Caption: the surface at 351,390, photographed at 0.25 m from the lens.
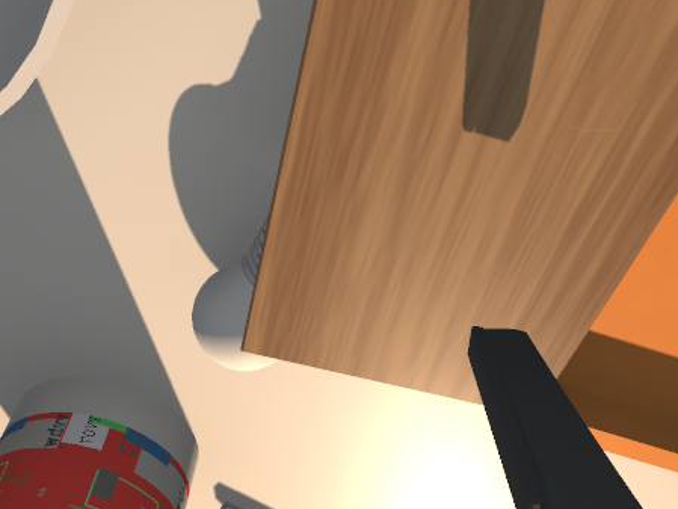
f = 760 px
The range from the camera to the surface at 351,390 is 0.25 m.
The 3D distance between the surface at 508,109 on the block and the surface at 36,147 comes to 0.139 m.
